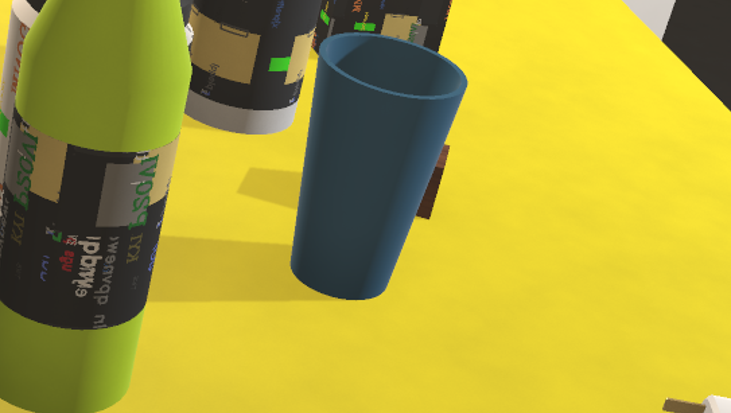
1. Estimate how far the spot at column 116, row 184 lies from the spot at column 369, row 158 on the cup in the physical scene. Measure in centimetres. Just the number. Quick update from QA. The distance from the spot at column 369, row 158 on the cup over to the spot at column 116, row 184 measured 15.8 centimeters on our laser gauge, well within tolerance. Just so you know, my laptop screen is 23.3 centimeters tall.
15.8
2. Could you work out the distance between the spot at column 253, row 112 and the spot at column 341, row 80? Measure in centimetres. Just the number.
18.5
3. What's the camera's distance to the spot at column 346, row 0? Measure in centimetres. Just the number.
95.9
